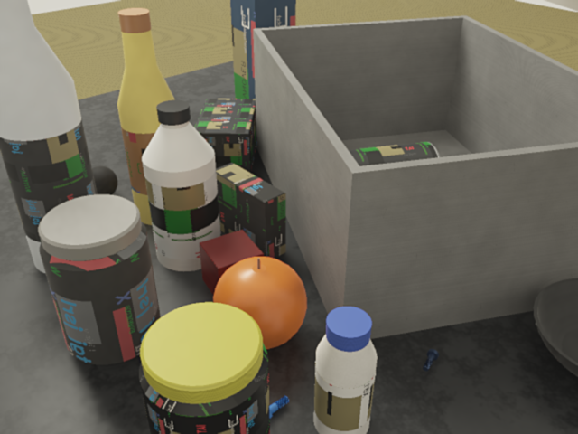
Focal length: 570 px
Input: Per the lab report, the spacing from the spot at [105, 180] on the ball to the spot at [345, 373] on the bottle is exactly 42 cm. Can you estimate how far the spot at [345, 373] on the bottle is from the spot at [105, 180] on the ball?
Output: 42 cm
